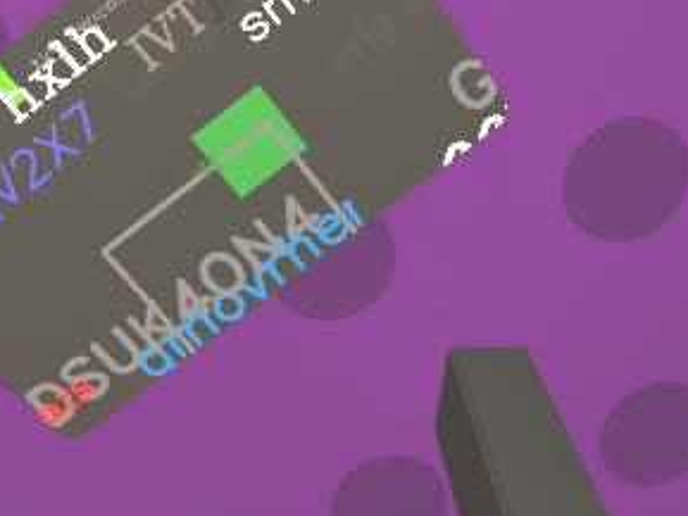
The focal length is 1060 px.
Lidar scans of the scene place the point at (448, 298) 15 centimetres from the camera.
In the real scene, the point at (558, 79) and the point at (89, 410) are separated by 7.7 centimetres, point to point.
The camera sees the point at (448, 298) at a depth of 15 centimetres.
